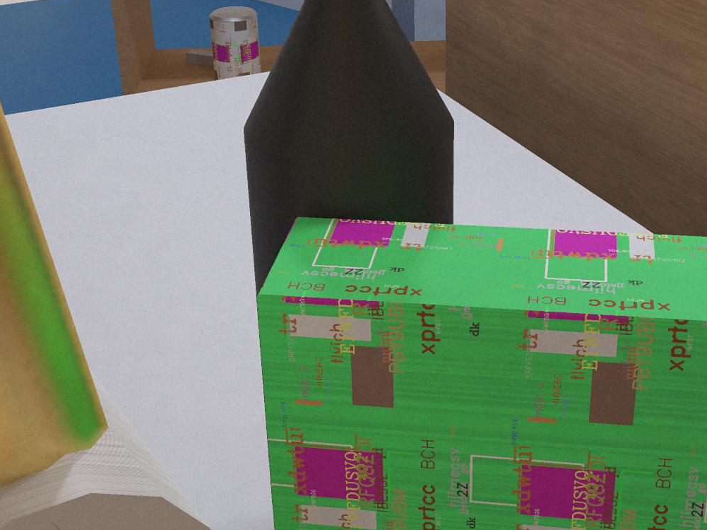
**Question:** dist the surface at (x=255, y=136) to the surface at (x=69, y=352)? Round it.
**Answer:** 19 cm

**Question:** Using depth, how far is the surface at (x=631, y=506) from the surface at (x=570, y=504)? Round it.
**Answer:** 2 cm

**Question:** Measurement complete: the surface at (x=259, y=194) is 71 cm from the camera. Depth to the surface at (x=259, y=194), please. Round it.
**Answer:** 71 cm

